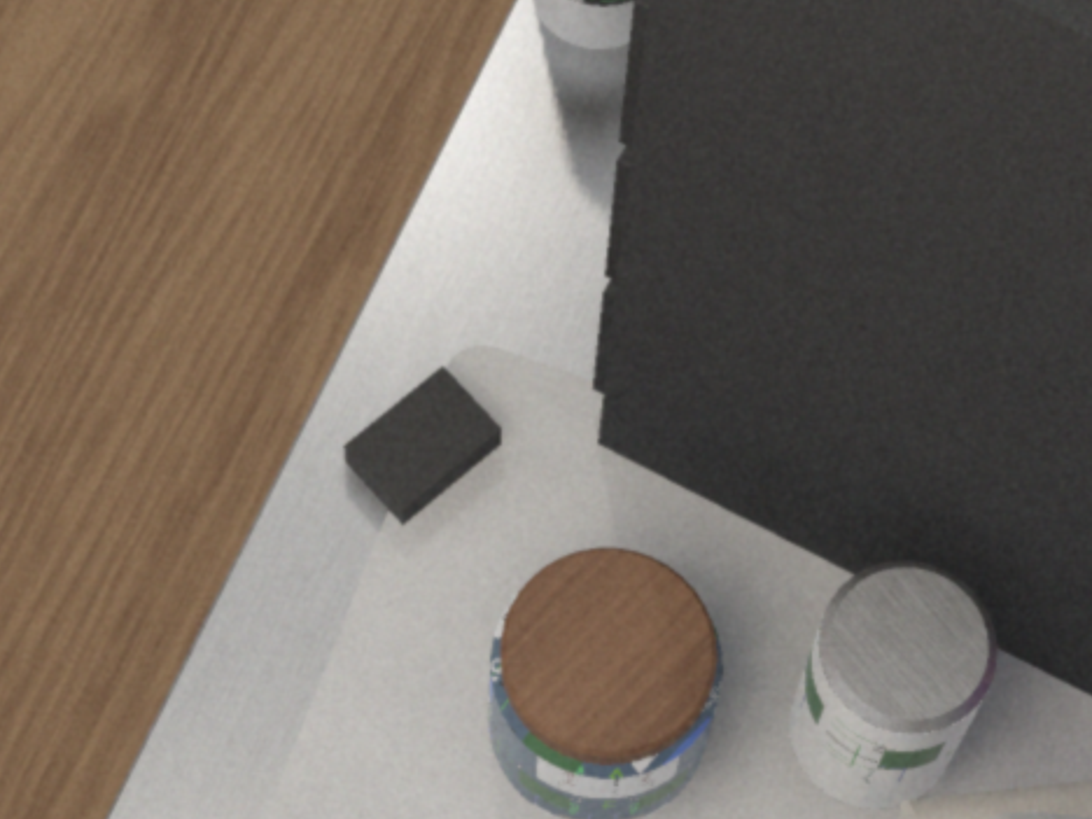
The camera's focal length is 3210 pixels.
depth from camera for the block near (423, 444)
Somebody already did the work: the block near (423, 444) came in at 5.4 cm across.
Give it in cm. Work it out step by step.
Actual size = 5.4 cm, as given
Opposite edges: (370, 488), (474, 402)
Size in the image = sqrt((474 - 370)^2 + (488 - 402)^2) = 135 px
Depth = focal length * actual size / size in the image = 3210 * 5.4 / 135 = 128.4 cm
